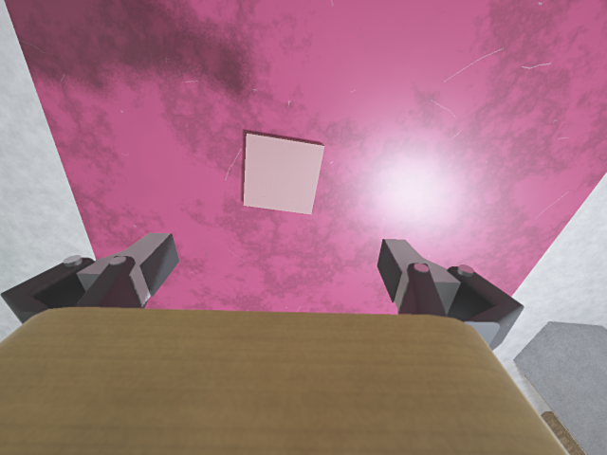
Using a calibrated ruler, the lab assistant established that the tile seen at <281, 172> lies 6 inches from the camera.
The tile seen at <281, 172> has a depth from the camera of 6 inches.
